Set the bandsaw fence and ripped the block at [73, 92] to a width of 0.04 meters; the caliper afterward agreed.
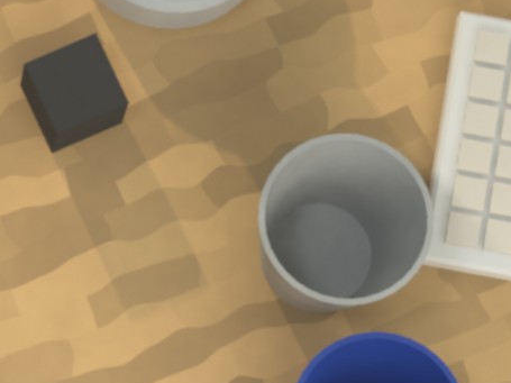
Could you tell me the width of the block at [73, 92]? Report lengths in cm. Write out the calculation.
Actual span = 4.0 cm (your figure)
So the width is 4.0 cm.
